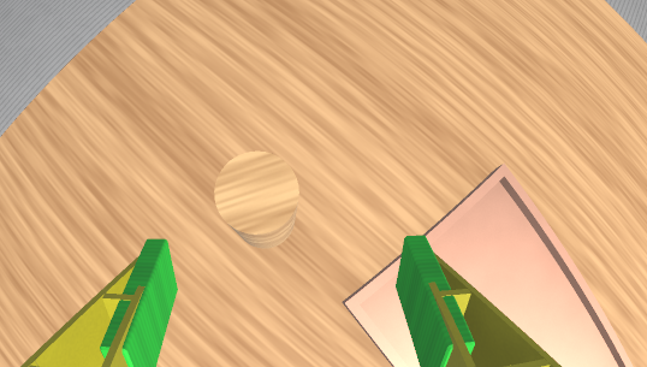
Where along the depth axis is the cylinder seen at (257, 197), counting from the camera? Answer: Close to 171 mm.
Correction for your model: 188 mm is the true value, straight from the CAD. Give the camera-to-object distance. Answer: That's 188 mm.
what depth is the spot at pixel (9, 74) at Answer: That's 1098 mm.
